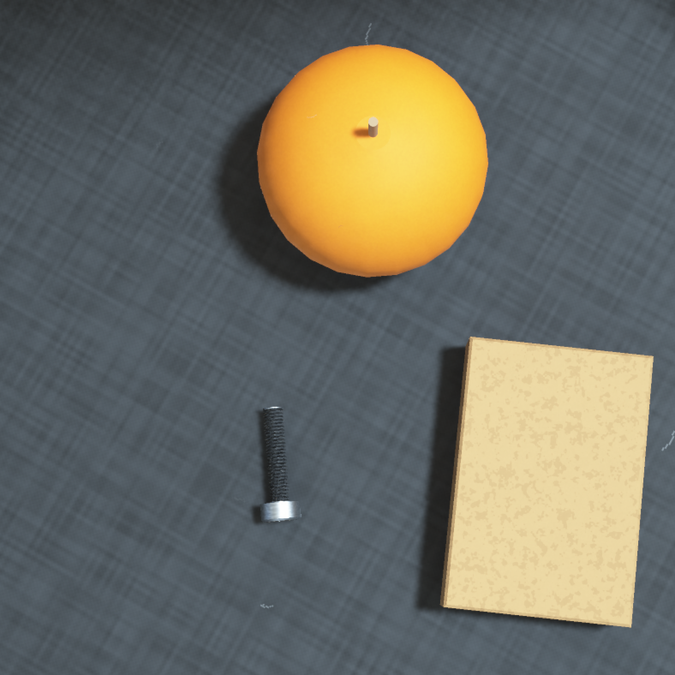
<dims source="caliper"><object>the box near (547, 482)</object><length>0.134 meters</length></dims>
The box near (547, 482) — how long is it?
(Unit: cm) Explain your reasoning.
Physical size = 13.4 cm (as stated)
So the length is 13.4 cm.
